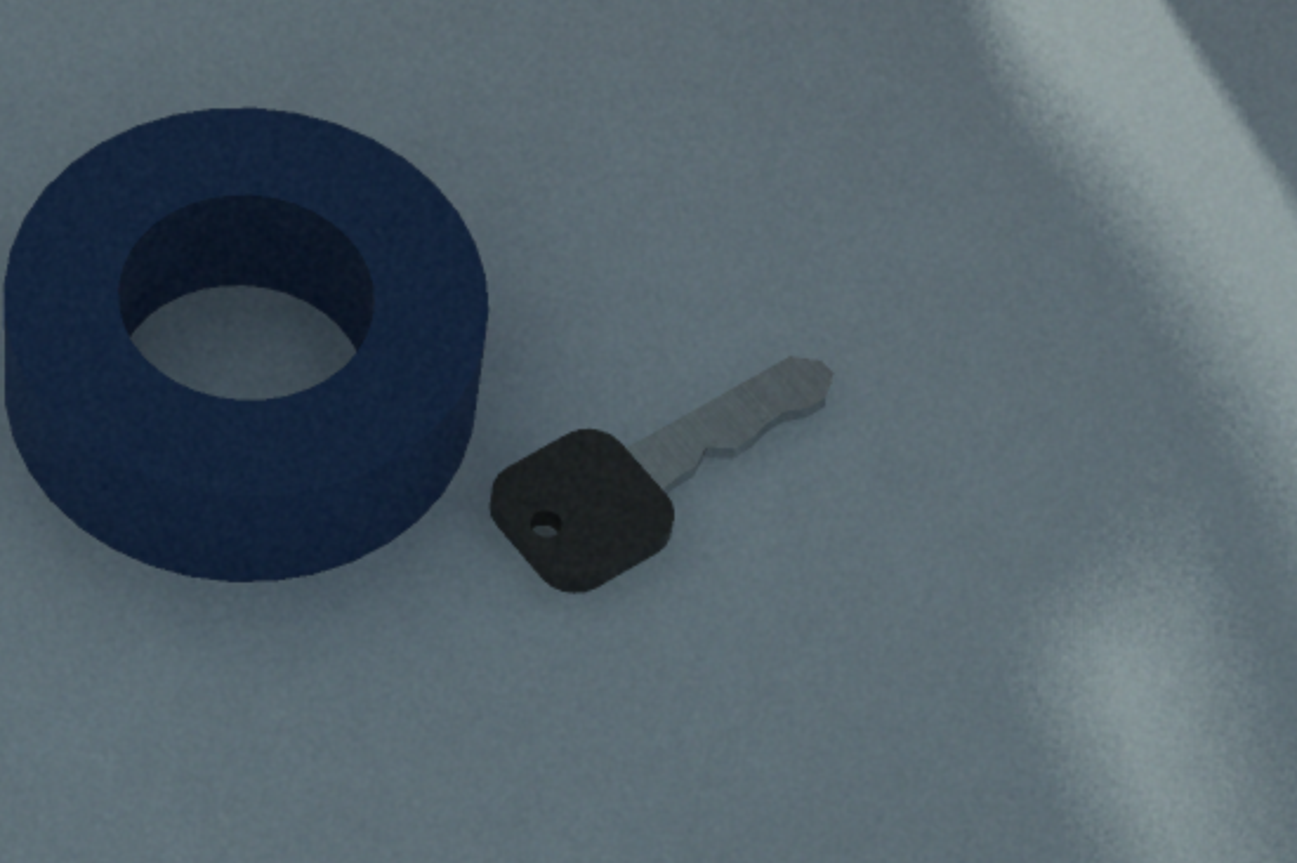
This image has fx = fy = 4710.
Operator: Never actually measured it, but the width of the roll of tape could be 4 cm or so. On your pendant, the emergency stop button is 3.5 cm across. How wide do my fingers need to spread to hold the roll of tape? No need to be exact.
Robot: 6 cm
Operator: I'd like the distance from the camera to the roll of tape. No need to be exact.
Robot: 57 cm
